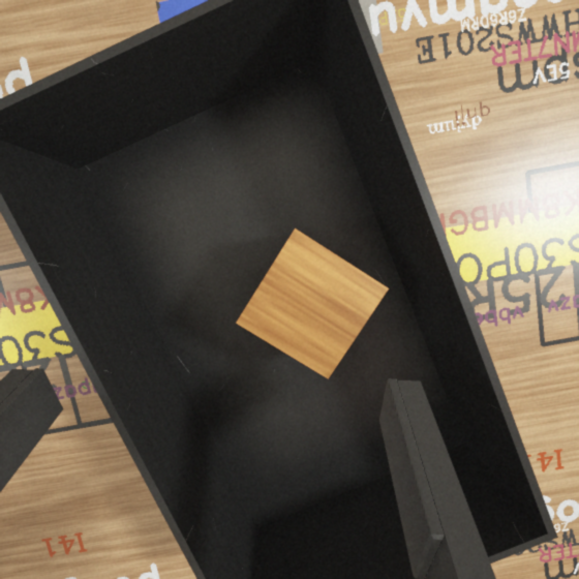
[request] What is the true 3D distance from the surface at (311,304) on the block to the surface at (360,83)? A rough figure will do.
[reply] 0.06 m
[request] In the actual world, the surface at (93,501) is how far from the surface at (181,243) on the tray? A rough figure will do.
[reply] 0.11 m
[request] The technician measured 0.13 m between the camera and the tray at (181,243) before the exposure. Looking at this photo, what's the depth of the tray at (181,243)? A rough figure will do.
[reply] 0.13 m
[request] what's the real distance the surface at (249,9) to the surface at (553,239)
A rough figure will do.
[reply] 0.13 m
